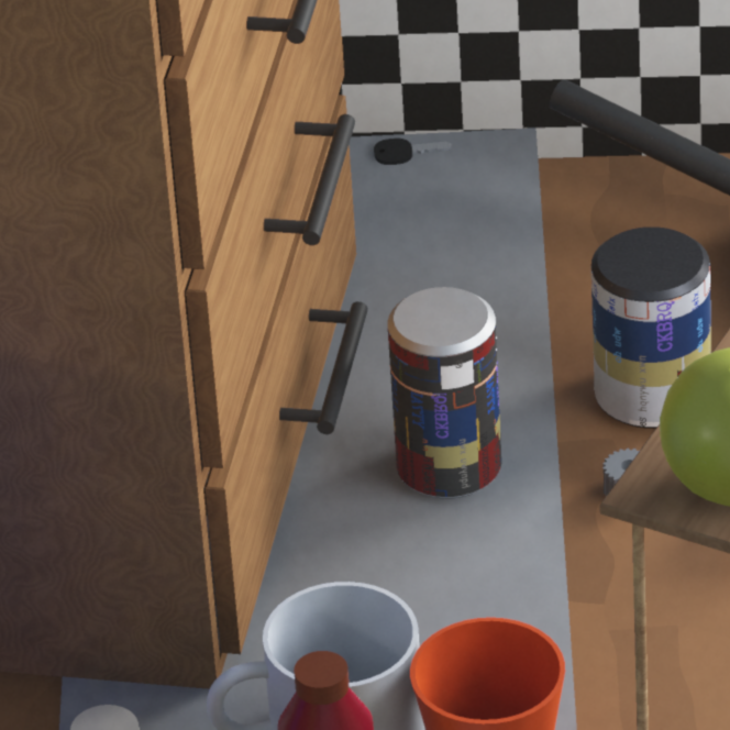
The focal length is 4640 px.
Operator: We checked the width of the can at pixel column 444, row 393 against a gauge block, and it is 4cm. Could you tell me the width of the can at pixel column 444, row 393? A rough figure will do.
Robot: 4cm
